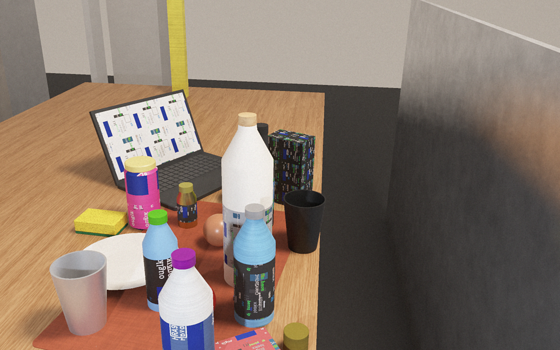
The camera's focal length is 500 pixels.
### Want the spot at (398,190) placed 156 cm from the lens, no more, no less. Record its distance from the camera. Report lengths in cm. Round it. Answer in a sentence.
The spot at (398,190) sits about 218 cm away.

